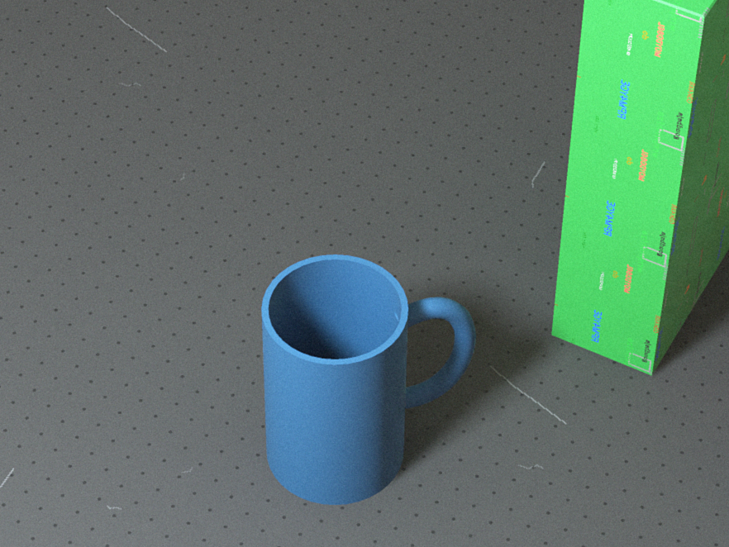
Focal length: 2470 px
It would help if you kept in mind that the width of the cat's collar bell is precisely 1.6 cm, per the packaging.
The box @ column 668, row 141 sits 109.6 cm from the camera.
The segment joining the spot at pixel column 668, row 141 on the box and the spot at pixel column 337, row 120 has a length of 27.8 cm.
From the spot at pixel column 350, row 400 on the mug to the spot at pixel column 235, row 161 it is 24.5 cm.
